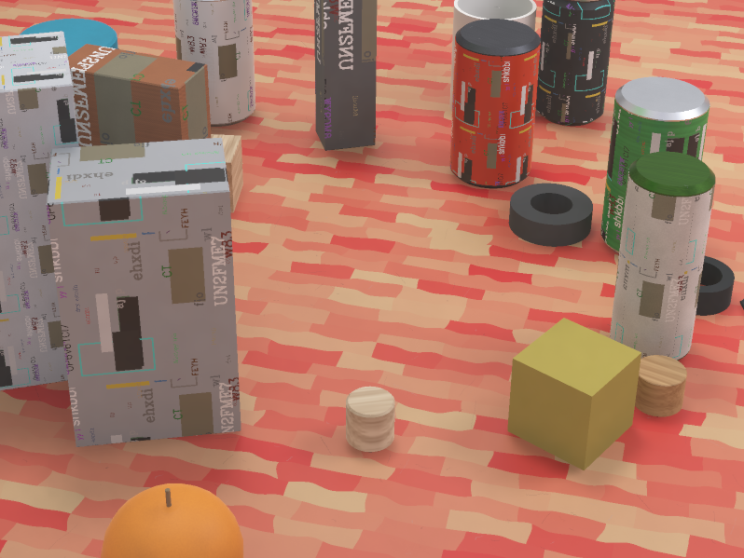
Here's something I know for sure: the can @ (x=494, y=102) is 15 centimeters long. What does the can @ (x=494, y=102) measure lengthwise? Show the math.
Real span = 15.0 cm, as given
So the length is 15.0 cm.
